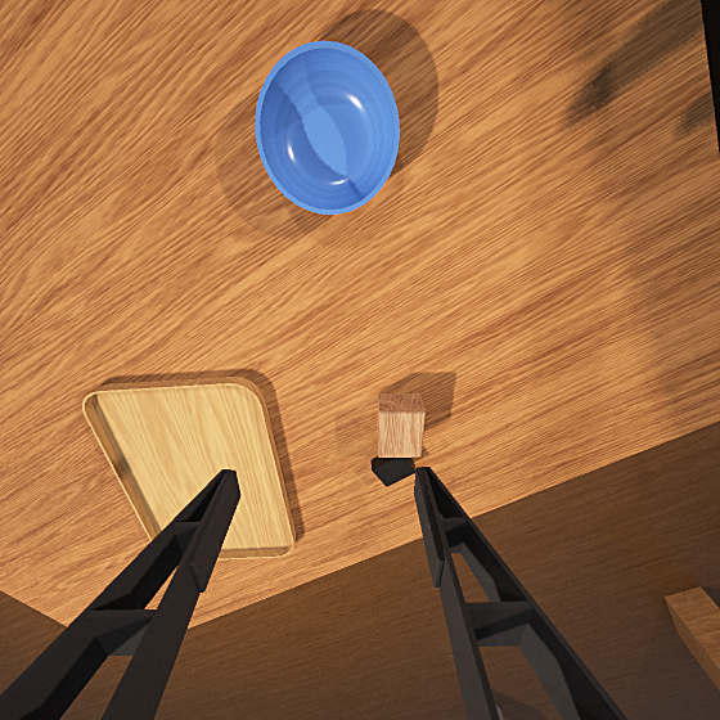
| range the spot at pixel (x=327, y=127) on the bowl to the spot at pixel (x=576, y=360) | 28 centimetres |
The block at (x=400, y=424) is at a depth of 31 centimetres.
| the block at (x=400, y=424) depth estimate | 31 centimetres |
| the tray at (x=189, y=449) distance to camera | 37 centimetres |
